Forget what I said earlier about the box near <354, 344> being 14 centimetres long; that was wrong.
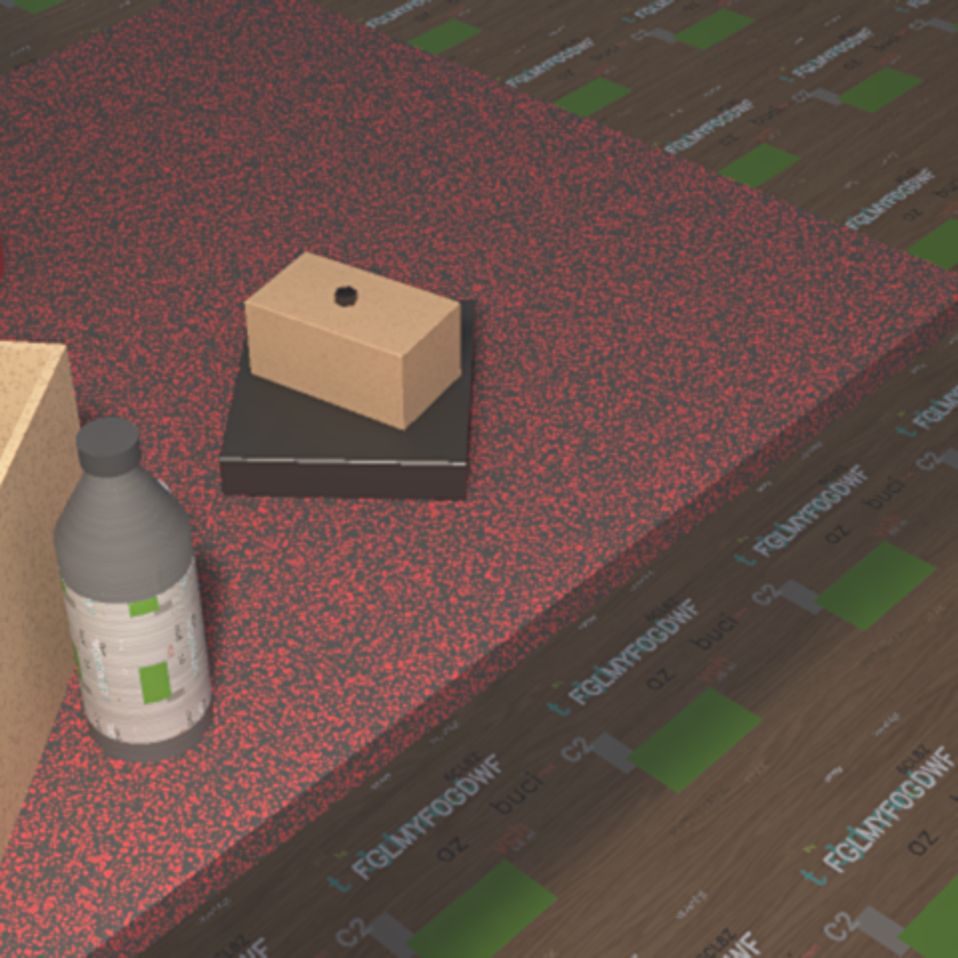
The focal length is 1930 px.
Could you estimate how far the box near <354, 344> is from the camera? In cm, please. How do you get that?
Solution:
True size: about 13.8 cm
Endpoints: (245, 304), (457, 374)
Size in pixels = sqrt((457 - 245)^2 + (374 - 304)^2) = 223 px
Depth = focal length * true size / size in pixels = 1930 * 13.8 / 223 = 119.4 cm
